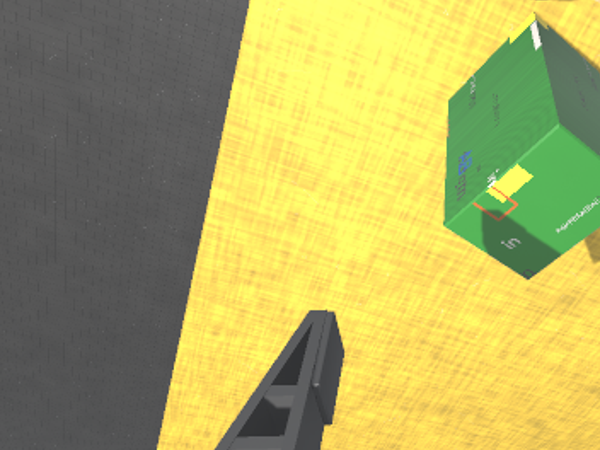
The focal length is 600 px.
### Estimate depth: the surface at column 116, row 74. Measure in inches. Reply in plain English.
Its depth is about 47.1 inches.

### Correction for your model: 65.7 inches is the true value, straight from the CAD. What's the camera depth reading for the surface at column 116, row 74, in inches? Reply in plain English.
Depth: 65.7 inches.

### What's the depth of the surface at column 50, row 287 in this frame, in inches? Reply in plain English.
90.3 inches.

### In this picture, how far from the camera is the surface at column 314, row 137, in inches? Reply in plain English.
It's 18.2 inches away.

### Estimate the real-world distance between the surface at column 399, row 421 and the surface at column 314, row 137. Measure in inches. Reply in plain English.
15.6 inches

